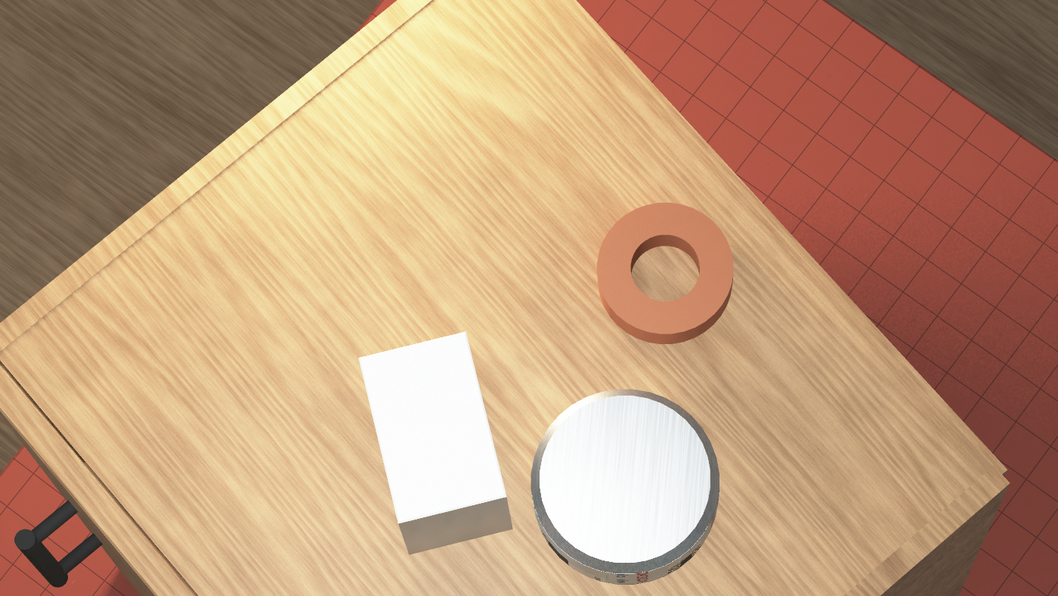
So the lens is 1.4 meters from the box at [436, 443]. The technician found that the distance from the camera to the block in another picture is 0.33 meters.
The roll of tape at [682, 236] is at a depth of 1.5 meters.
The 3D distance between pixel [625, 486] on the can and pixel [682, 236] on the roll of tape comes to 0.1 meters.
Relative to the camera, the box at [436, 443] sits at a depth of 1.4 meters.
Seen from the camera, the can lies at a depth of 1.4 meters.
